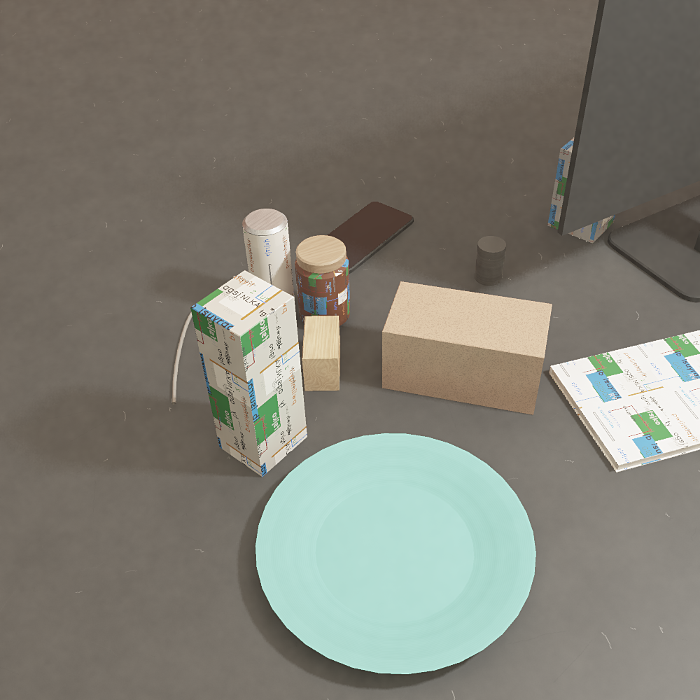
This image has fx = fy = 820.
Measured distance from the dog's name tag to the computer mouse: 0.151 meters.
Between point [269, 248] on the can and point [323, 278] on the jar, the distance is 0.073 meters.
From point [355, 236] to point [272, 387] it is 0.412 meters.
